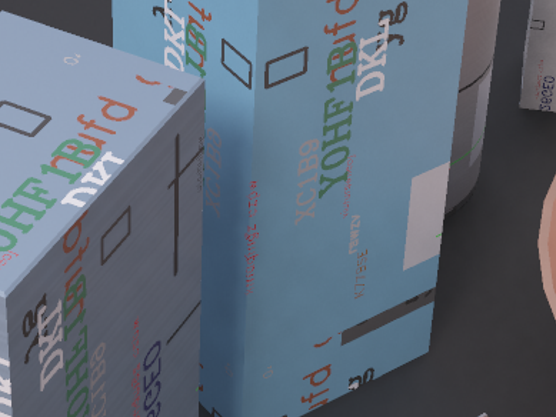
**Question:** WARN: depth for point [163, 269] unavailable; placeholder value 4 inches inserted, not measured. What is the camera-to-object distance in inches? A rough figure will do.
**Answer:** 21

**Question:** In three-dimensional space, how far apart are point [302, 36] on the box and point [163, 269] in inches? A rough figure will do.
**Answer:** 3

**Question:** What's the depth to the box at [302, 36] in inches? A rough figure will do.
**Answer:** 22

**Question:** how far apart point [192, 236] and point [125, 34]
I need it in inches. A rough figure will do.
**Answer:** 4

